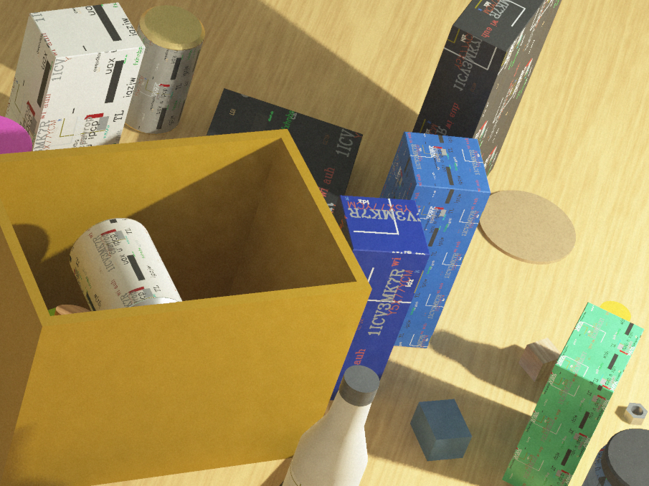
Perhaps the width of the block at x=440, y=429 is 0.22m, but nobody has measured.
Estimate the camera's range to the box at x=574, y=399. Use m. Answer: 2.38m
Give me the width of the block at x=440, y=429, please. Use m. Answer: 0.05m
